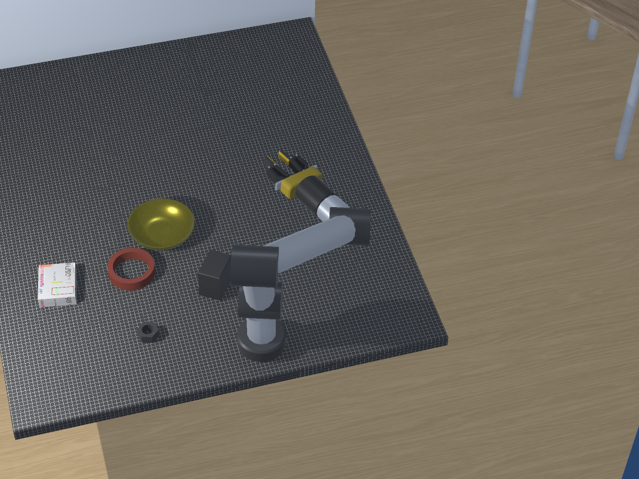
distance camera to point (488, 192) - 4.02 meters.
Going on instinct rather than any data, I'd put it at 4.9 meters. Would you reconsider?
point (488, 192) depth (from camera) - 4.02 meters.
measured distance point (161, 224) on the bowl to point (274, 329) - 0.42 meters.
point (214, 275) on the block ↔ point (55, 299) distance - 0.34 meters.
